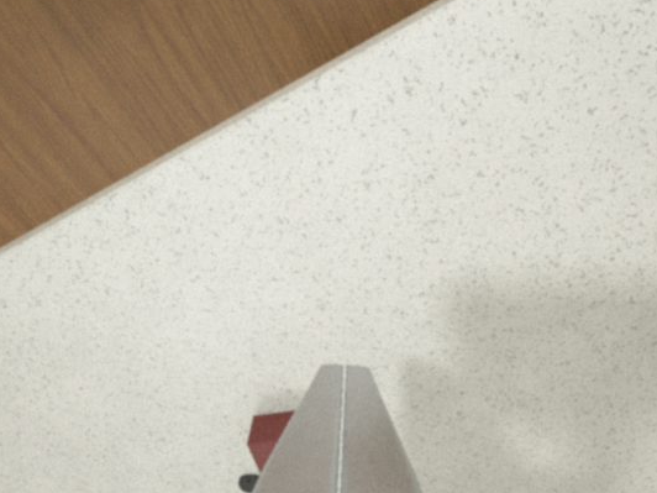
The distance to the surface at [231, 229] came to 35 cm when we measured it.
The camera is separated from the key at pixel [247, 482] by 49 cm.
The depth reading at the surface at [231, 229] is 35 cm.
